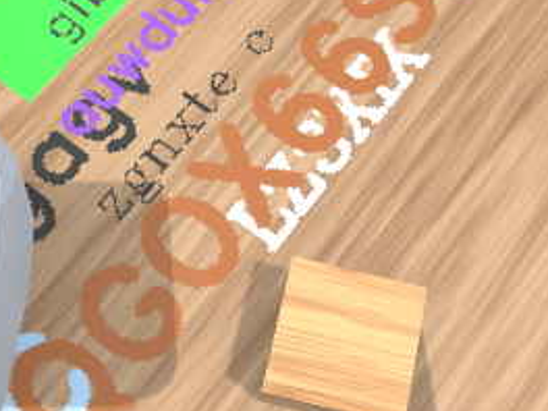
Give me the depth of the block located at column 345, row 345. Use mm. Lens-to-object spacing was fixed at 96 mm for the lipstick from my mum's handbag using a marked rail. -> I'd say 134 mm.
